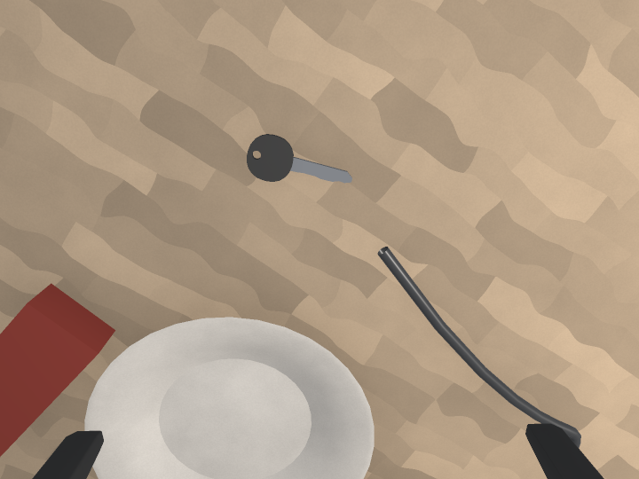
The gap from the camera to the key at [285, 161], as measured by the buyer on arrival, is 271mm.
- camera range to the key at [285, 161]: 271mm
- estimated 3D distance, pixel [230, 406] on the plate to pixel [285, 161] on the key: 178mm
